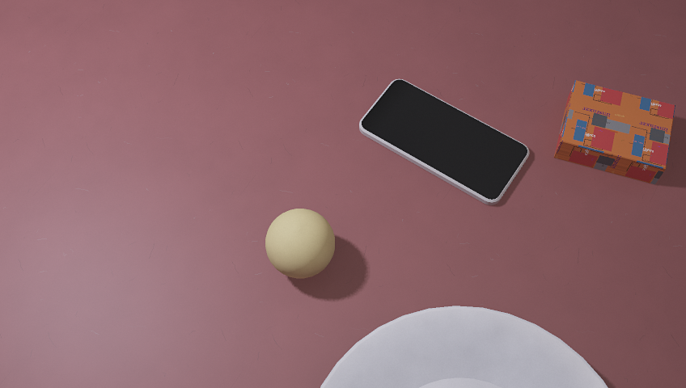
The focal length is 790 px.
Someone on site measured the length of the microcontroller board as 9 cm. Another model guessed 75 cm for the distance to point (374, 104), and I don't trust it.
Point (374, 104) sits 73 cm from the camera.
